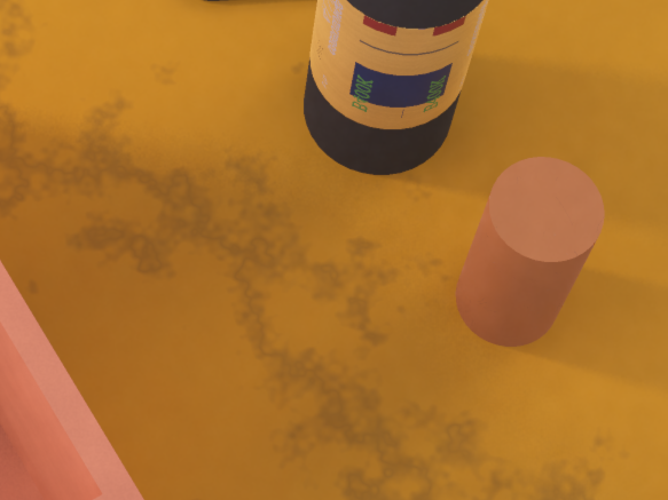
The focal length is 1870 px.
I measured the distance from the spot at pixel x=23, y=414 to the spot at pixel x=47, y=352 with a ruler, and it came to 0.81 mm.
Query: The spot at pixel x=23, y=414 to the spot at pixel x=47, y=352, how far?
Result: Roughly 78 mm. The 0.81 mm figure must have the wrong number or unit.
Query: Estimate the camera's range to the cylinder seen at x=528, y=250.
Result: 641 mm
